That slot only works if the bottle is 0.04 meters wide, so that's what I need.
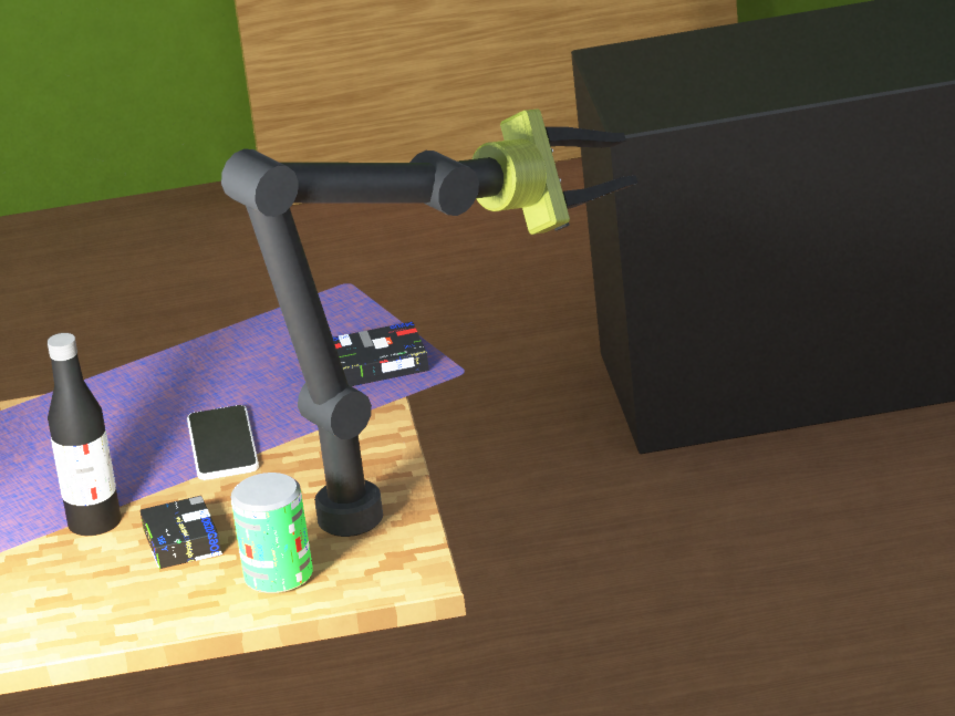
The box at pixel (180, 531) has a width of 0.07 meters.
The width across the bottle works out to 0.06 meters.
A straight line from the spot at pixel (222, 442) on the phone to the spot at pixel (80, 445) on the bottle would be 0.24 meters long.
